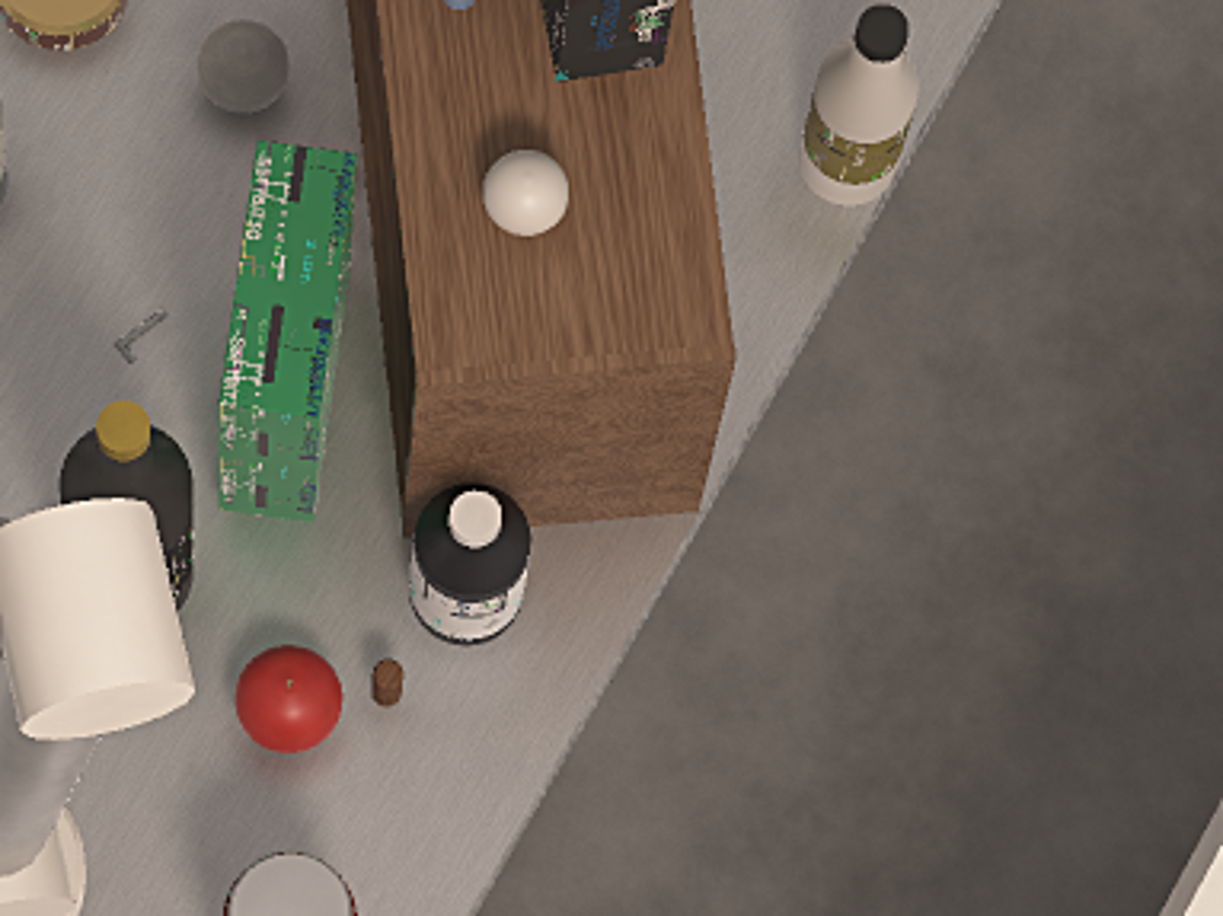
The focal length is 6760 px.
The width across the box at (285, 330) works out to 0.06 metres.
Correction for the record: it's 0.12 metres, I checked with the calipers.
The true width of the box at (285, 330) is 0.12 metres.
